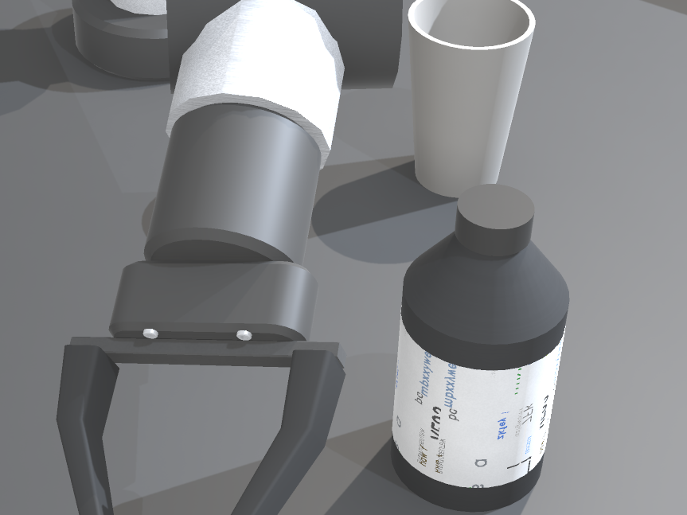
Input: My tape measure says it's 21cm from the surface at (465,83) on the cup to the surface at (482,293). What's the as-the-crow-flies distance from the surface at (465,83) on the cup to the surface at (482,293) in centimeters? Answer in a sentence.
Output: The vector from the surface at (465,83) on the cup to the surface at (482,293) has a length of 21cm.
